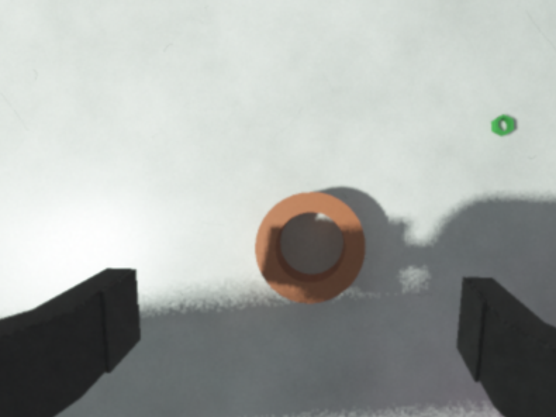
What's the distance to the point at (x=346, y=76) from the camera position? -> about 7.1 inches
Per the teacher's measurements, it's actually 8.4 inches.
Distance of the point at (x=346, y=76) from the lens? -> 8.4 inches
